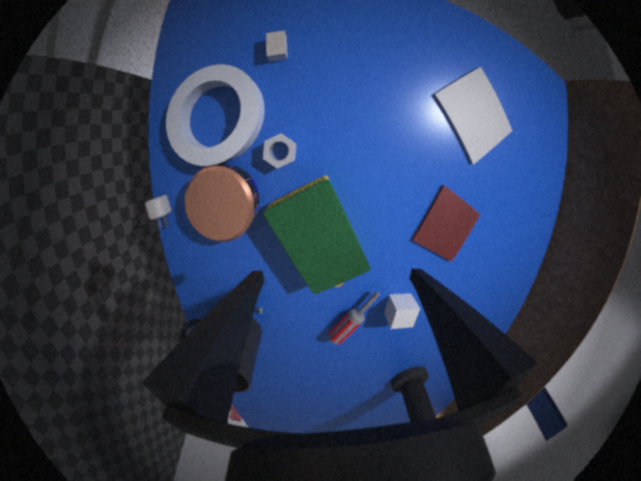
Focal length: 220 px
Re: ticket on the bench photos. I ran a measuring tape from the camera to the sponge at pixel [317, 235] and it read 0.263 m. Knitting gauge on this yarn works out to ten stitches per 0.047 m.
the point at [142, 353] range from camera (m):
0.503
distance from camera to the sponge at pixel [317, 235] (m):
0.263
